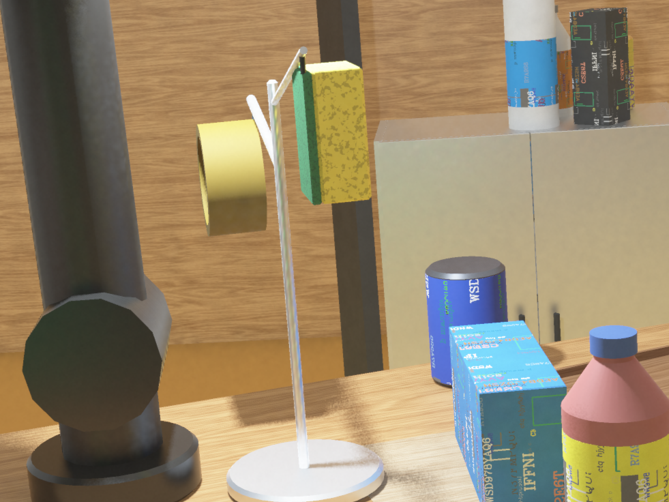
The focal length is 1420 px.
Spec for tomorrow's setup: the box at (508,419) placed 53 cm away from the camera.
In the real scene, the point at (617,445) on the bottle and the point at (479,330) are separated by 27.3 cm, point to point.
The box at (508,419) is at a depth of 101.6 cm.
